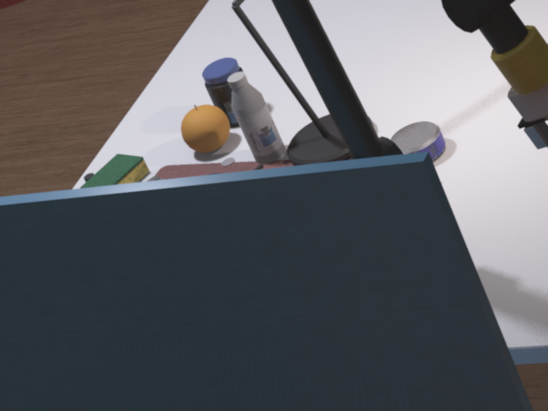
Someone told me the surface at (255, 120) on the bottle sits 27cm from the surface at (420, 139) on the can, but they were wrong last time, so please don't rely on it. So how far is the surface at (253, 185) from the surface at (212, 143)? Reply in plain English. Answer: They're about 98cm apart.
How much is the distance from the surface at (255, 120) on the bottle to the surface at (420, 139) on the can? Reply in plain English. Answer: Roughly 30cm in a straight line.
